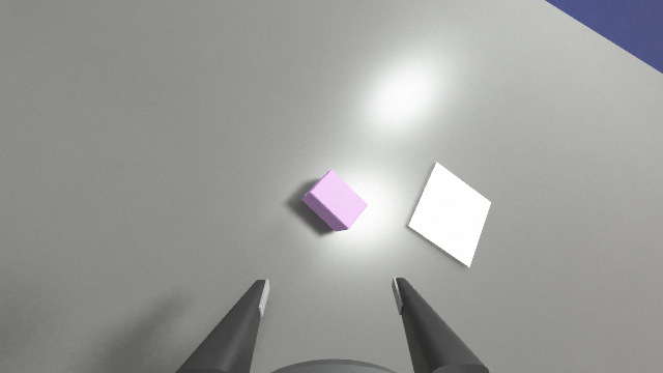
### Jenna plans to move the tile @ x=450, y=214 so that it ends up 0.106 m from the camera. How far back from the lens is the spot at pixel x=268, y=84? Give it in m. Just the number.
0.258

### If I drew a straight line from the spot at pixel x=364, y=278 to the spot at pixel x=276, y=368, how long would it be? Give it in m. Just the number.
0.099

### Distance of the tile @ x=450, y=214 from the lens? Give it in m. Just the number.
0.288

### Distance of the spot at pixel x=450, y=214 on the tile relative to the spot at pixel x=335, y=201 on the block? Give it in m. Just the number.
0.141

